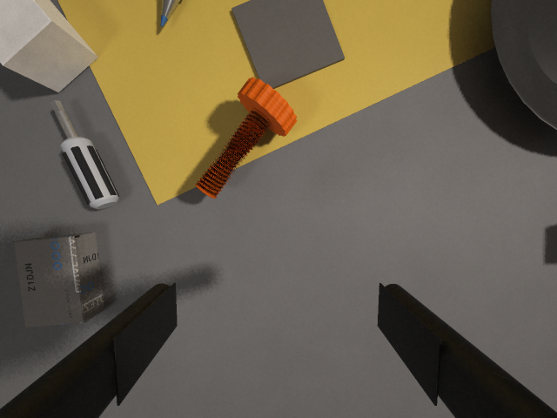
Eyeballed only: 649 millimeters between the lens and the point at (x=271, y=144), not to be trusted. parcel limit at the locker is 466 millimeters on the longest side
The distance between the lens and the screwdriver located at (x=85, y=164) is 188 millimeters.
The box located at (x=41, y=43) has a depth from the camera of 168 millimeters.
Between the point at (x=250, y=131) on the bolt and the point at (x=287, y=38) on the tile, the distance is 96 millimeters.
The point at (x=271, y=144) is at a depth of 207 millimeters.
